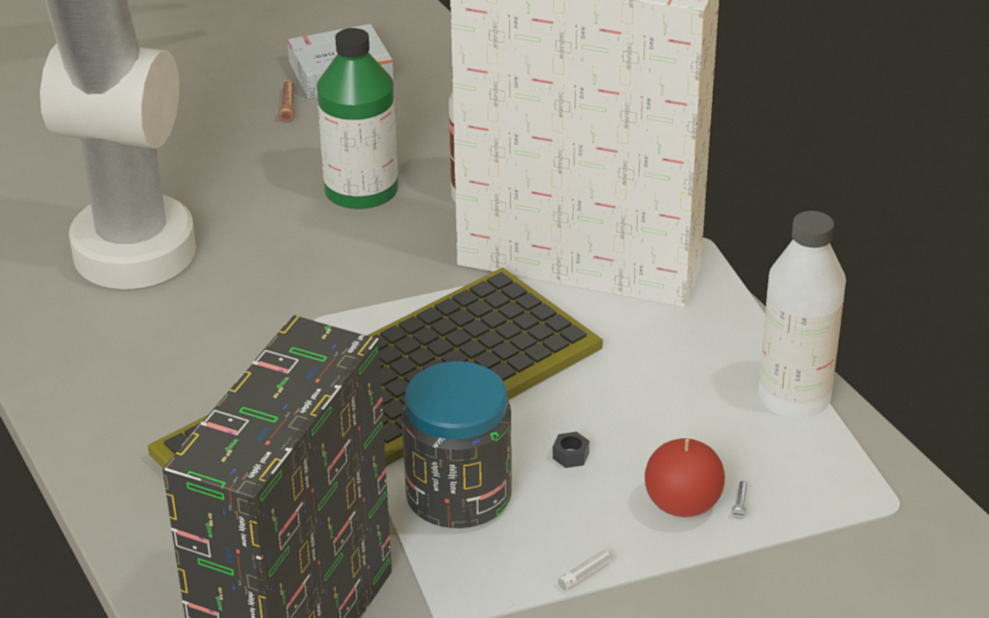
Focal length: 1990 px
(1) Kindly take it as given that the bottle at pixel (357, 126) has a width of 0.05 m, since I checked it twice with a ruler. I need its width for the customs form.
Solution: 0.05 m
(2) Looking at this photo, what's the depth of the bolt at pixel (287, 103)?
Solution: 1.45 m
